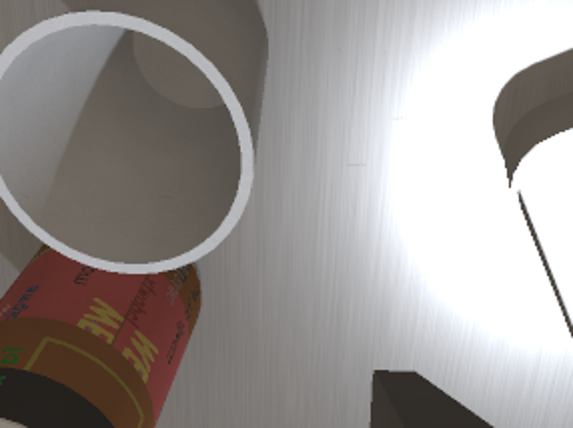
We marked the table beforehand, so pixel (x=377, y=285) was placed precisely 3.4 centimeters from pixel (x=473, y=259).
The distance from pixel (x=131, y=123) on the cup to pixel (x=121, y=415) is 8.5 centimeters.
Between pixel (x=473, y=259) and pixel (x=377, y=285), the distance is 3.4 centimeters.
